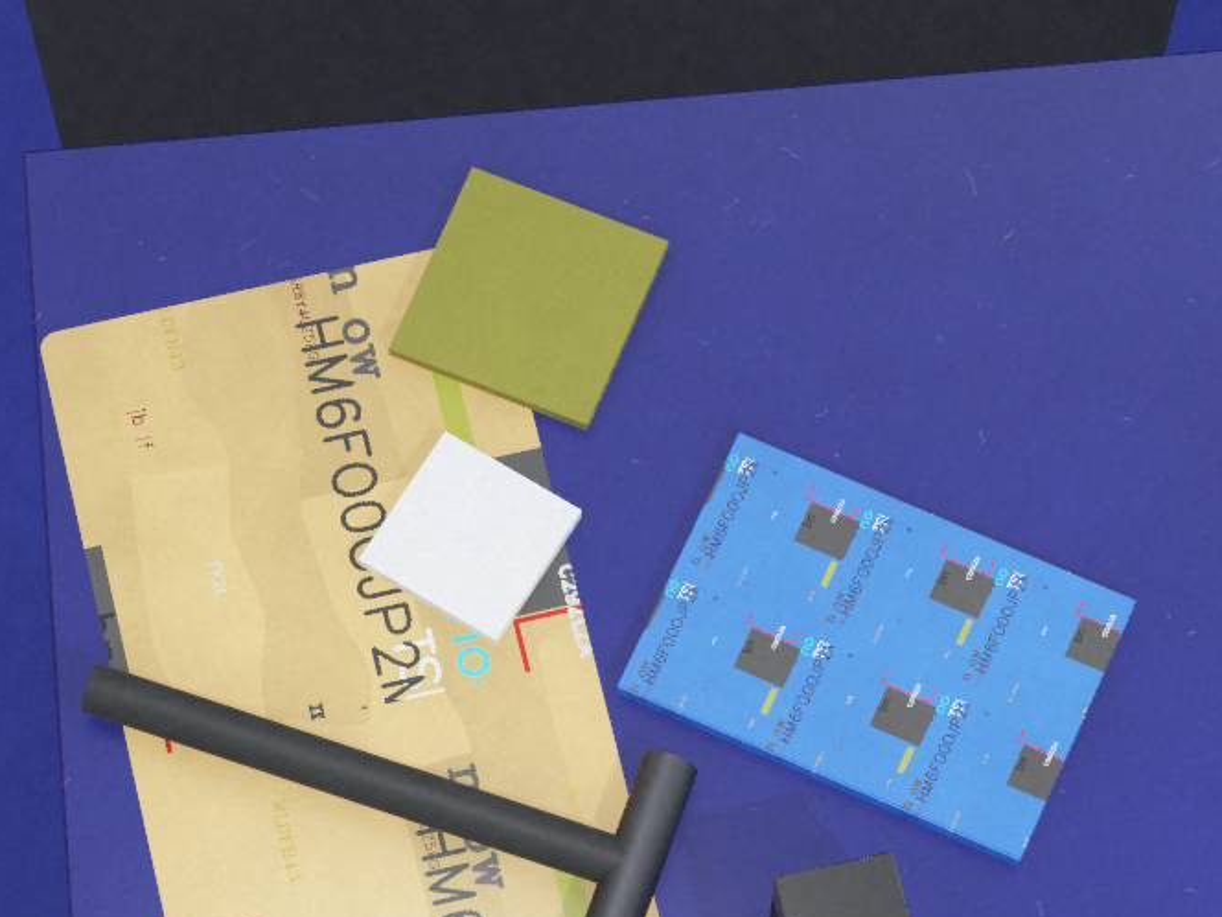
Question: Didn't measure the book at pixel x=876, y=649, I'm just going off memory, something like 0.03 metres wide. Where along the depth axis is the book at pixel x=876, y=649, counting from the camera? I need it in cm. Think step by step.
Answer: True size ~ 14.4 cm
Endpoints: (817, 780), (932, 514)
Size in pixels = sqrt((932 - 817)**2 + (780 - 514)**2) = 290 px
Focal length ~ 4710 px
Distance = focal length * true size / size in pixels = 4710 * 14.4 / 290 = 233.9 cm
